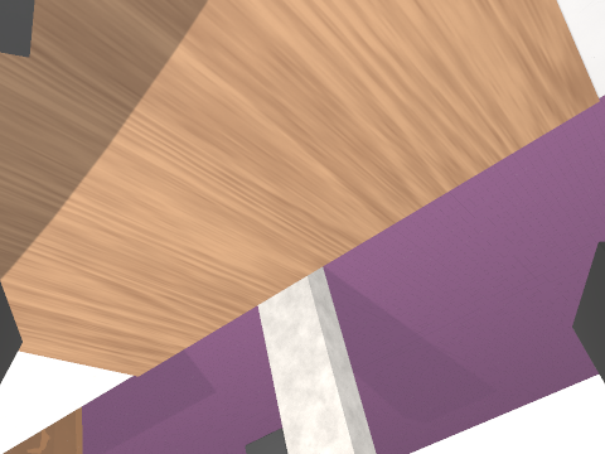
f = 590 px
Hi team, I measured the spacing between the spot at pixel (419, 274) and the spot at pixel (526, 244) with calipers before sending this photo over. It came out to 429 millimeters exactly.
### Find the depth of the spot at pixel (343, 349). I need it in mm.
1849 millimeters

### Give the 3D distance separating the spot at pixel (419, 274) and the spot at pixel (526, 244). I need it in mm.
429 millimeters

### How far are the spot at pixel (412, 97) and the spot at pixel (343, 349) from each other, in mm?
1626 millimeters

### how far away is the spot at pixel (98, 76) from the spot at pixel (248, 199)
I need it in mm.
108 millimeters

